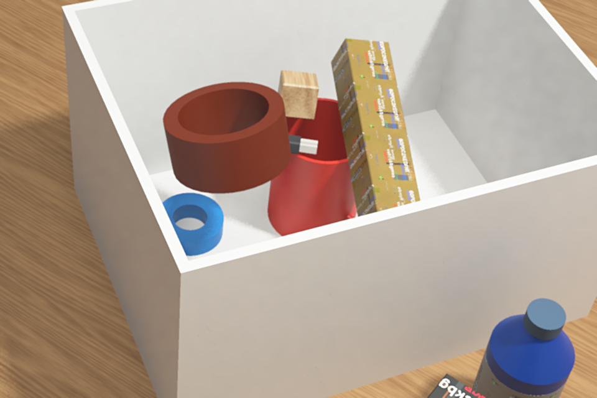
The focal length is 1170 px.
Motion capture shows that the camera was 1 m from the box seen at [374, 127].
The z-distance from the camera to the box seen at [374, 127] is 1 m.
